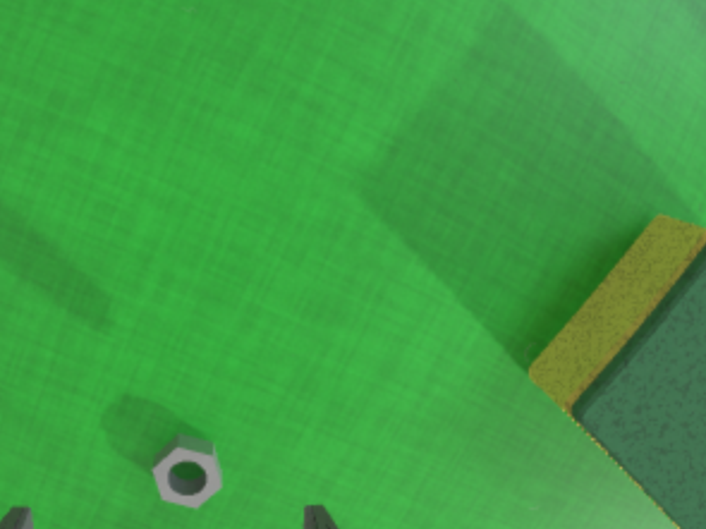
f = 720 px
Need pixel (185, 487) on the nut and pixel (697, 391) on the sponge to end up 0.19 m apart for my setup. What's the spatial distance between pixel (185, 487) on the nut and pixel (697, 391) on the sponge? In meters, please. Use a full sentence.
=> Going straight from pixel (185, 487) on the nut to pixel (697, 391) on the sponge covers 0.135 m.
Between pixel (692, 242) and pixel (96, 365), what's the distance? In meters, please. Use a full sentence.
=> A string stretched from pixel (692, 242) to pixel (96, 365) would measure 0.153 m.
